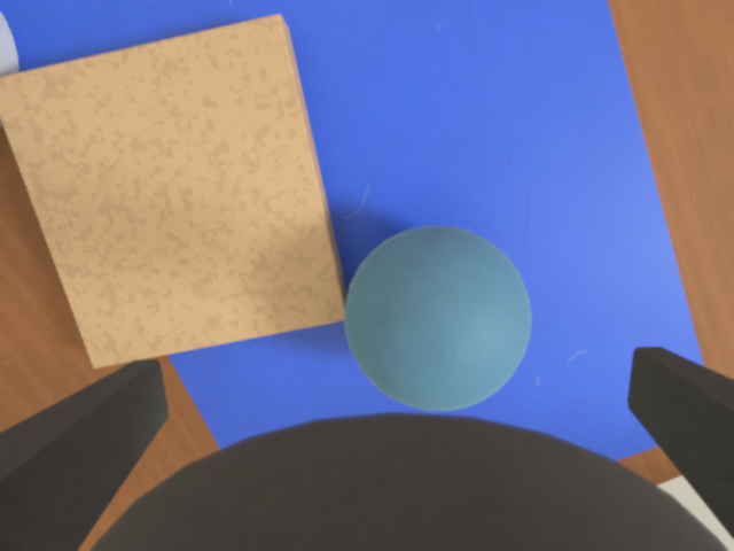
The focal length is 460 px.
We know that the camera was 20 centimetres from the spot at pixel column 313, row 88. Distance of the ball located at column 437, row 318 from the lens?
15 centimetres

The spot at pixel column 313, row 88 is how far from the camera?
20 centimetres

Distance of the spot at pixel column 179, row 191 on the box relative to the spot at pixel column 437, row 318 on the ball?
11.7 centimetres

